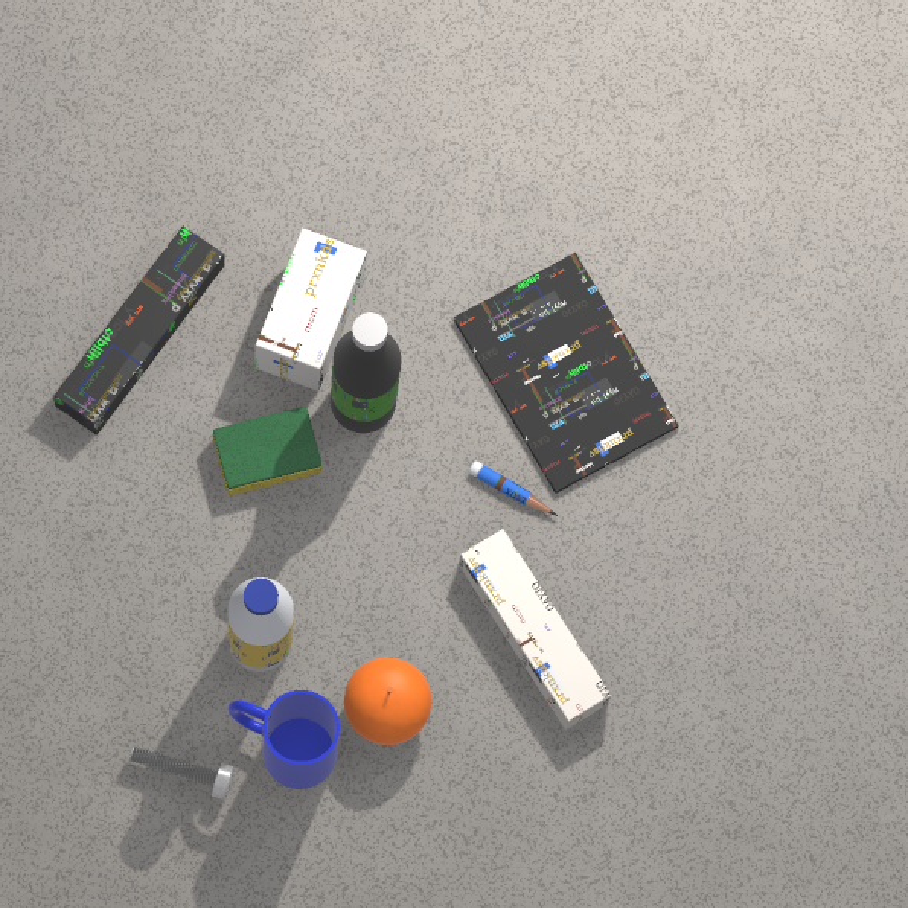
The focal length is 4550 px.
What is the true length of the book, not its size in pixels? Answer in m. 0.19m
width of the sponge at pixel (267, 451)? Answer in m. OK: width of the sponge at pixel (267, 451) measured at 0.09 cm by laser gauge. It looks closer to 0.09m, so I'd double-check that 0.09 cm.
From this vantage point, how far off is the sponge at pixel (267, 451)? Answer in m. 4.09m
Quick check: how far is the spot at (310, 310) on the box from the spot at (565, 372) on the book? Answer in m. 0.25m
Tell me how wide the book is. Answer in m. 0.13m
